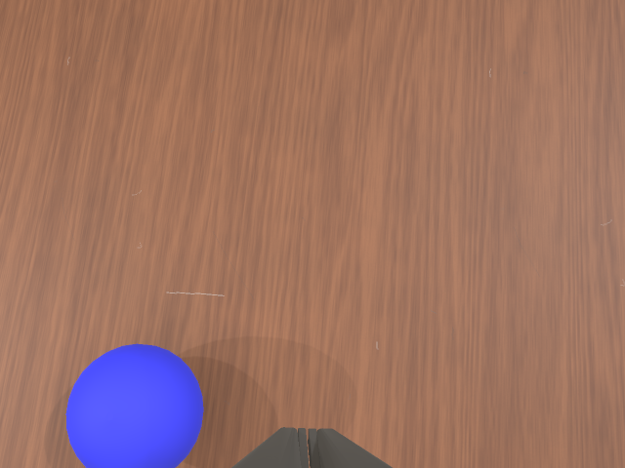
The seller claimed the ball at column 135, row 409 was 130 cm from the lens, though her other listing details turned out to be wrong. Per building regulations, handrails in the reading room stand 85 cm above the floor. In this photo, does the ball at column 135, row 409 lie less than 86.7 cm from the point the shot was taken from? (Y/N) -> Y.
